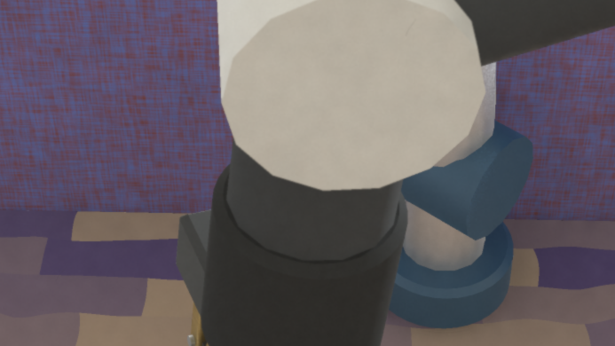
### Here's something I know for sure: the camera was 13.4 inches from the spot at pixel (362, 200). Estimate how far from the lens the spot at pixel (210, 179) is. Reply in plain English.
The z-distance from the camera to the spot at pixel (210, 179) is 30.8 inches.

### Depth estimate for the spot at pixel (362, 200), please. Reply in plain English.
The camera is separated from the spot at pixel (362, 200) by 13.4 inches.

